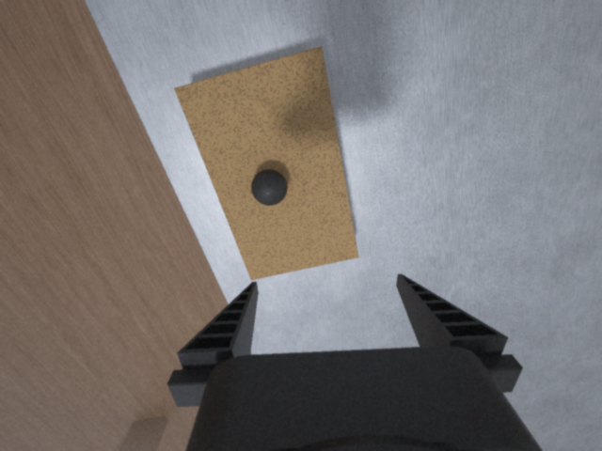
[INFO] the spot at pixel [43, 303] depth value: 1322 mm
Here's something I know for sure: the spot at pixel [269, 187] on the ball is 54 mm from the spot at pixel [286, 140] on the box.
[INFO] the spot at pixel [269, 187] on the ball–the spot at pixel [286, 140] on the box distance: 54 mm
